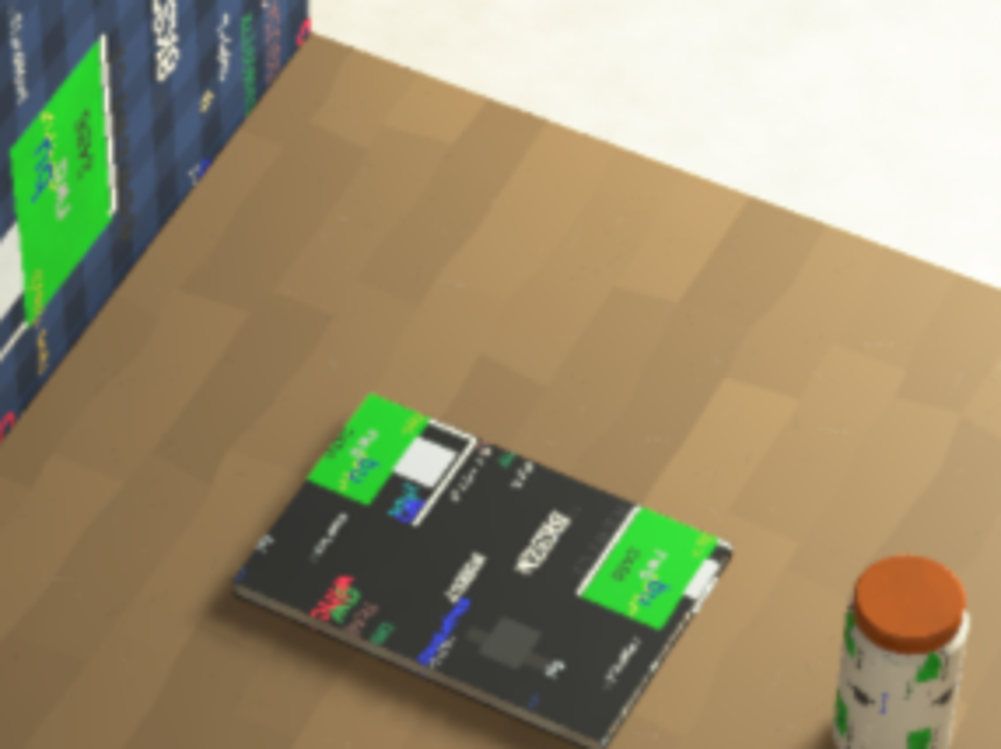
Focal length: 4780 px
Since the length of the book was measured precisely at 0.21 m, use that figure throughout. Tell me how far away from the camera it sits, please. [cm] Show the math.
Actual size = 21.0 cm (from the question)
Endpoints: (301, 490), (667, 650)
Size in the image = sqrt((667 - 301)^2 + (650 - 490)^2) = 399 px
Distance = focal length * actual size / size in the image = 4780 * 21.0 / 399 = 251.6 cm
